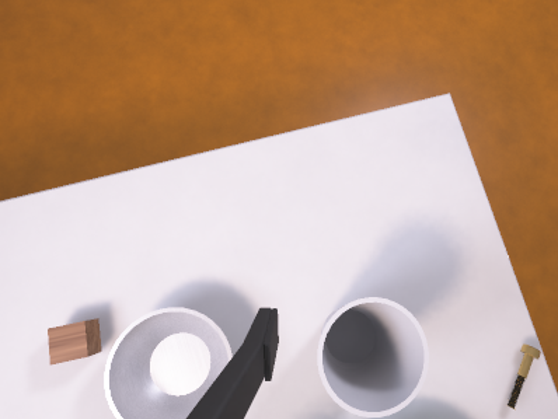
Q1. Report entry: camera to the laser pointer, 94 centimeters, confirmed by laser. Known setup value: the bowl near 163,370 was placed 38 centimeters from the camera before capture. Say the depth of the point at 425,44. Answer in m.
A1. 1.116 m

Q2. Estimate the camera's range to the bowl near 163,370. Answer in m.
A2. 0.38 m

